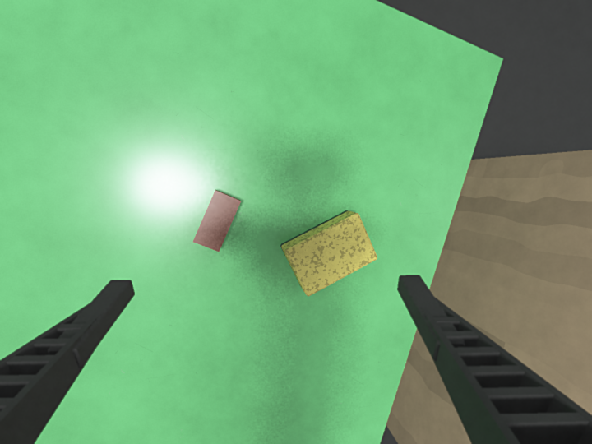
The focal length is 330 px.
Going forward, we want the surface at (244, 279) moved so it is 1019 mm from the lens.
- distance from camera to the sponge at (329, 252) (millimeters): 348
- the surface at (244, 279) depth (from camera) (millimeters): 368
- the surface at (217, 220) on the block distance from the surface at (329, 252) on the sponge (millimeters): 121
